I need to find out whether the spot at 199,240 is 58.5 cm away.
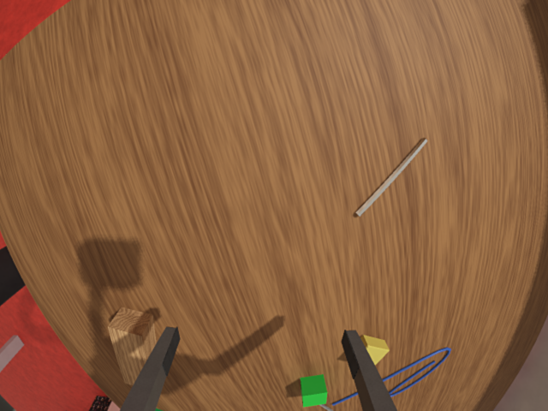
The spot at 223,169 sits 17.1 cm from the camera.
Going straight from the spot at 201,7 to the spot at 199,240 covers 16.9 cm.
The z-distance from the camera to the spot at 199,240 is 18.4 cm.
